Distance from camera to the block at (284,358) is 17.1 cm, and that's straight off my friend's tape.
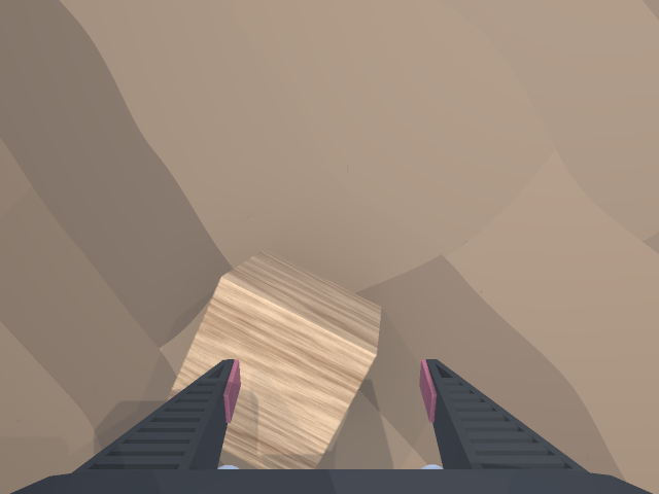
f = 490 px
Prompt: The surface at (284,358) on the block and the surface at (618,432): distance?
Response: Straight line: 15.8 cm.

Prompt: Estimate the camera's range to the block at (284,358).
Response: The camera is 17.1 cm from the block at (284,358).

